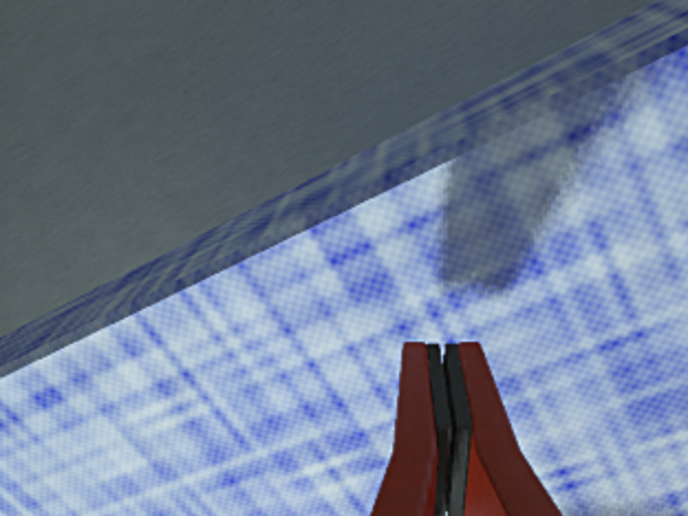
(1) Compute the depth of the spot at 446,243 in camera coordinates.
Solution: 11.4 cm
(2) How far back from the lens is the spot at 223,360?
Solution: 13.3 cm
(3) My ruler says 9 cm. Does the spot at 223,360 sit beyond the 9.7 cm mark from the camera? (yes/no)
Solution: no
